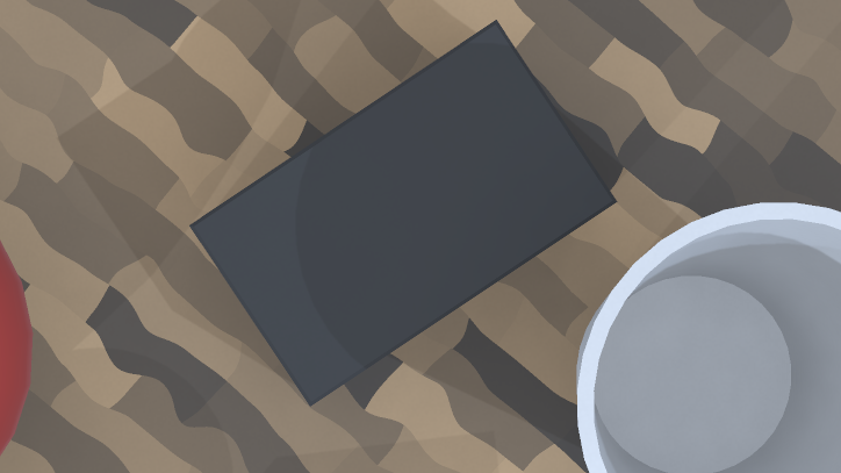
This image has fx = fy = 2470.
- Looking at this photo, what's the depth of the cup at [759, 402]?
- ~554 millimeters
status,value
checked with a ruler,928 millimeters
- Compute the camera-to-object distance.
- 928 millimeters
